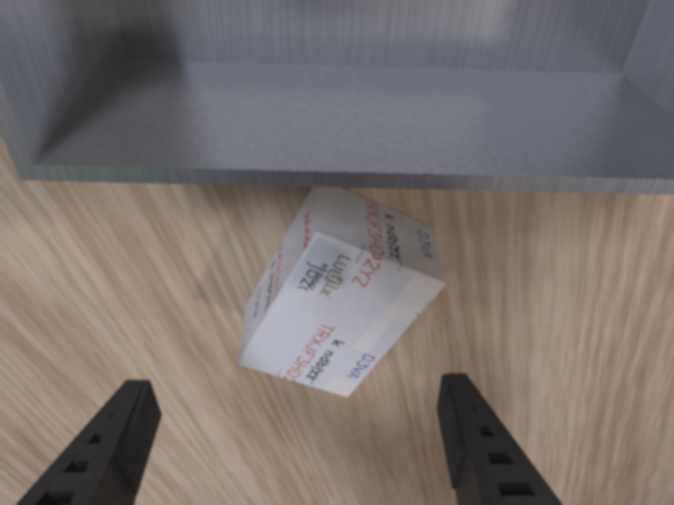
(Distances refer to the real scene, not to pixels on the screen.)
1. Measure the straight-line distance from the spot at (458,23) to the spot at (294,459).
about 219 millimetres
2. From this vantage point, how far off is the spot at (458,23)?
about 131 millimetres
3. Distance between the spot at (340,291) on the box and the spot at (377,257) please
about 16 millimetres
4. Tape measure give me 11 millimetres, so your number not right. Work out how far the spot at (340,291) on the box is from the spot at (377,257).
11 millimetres
